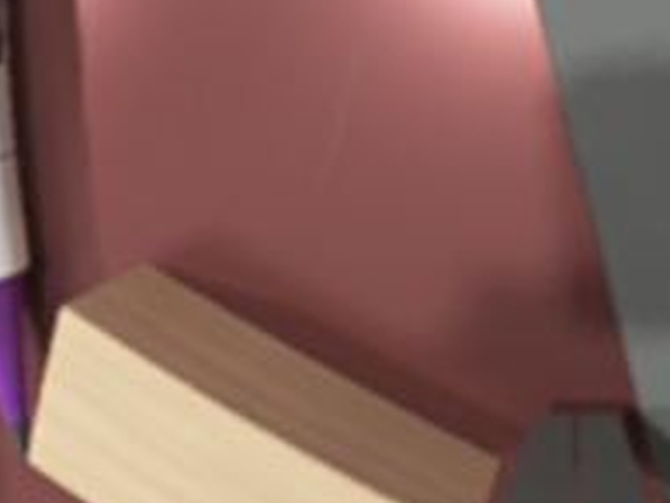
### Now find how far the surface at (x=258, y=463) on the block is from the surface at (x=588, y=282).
Approximately 57 millimetres.

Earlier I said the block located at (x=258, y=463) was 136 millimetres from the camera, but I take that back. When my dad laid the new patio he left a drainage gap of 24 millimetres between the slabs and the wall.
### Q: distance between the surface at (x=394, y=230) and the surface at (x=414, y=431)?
Approximately 33 millimetres.

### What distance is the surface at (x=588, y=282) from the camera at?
Approximately 128 millimetres.

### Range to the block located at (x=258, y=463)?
Approximately 126 millimetres.

